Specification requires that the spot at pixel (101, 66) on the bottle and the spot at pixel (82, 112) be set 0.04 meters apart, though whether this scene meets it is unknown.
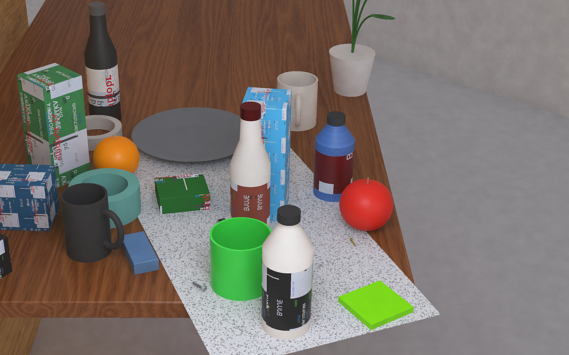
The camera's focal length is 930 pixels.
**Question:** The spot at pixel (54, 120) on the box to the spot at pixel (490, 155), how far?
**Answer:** Around 2.54 meters.

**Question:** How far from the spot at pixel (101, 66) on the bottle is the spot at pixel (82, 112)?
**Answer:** Around 0.2 meters.

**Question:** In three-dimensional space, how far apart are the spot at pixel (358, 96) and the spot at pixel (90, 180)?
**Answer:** Around 0.65 meters.

